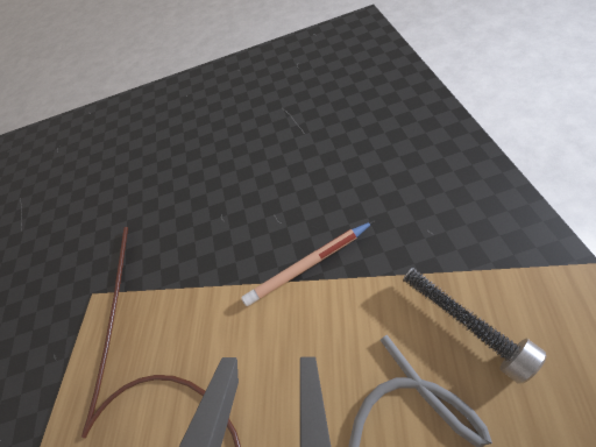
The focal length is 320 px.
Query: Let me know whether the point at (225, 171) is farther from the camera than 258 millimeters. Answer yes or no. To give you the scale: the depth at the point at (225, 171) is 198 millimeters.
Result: No
